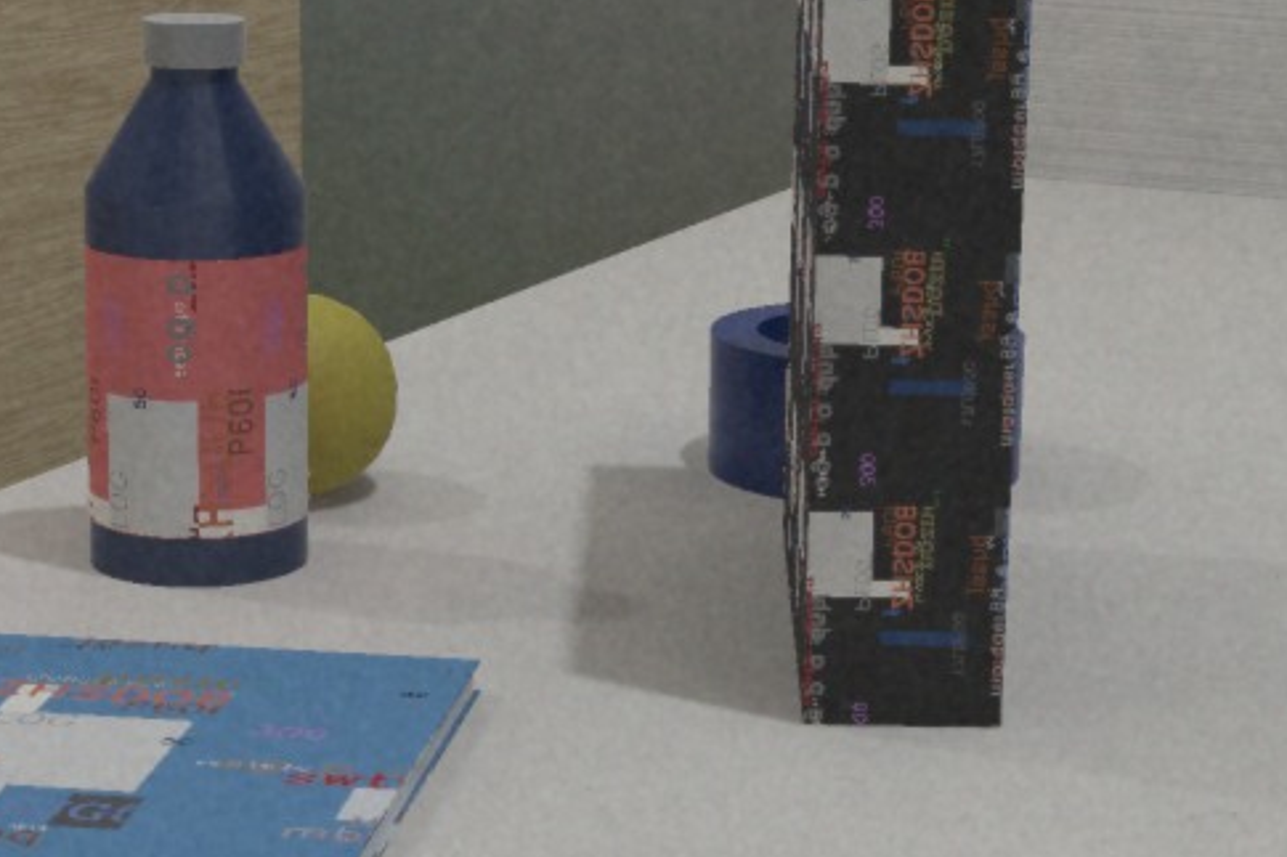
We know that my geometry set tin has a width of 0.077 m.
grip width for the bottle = 0.064 m
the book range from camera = 0.811 m
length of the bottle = 0.168 m
